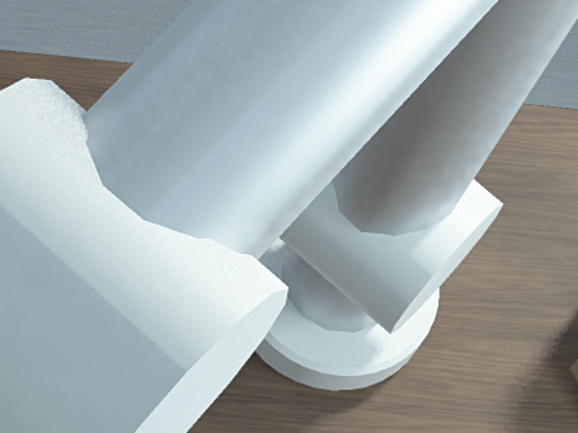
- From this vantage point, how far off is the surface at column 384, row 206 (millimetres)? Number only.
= 1030
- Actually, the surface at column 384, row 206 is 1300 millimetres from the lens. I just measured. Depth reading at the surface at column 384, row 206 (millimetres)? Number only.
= 1300
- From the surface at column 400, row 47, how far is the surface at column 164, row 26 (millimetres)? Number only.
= 2086
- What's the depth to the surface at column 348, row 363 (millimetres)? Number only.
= 1480
